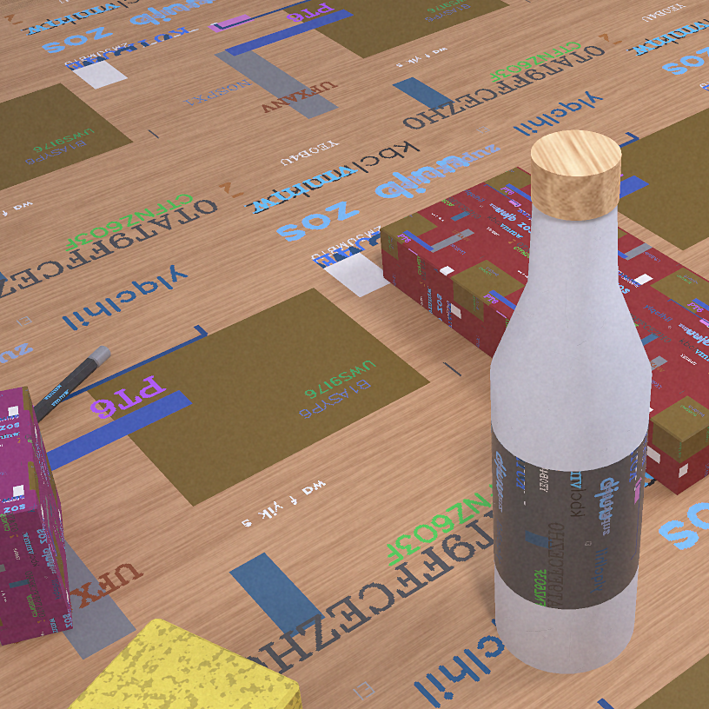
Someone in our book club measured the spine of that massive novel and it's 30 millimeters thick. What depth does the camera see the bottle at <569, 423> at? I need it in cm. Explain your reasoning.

Actual size ~ 5.8 cm
Edge pixels: (491, 402), (649, 402)
Size in pixels = 649 - 491 = 158 px
Focal length ~ 1390 px
Depth = focal length * actual size / size in pixels = 1390 * 5.8 / 158 = 51.0 cm
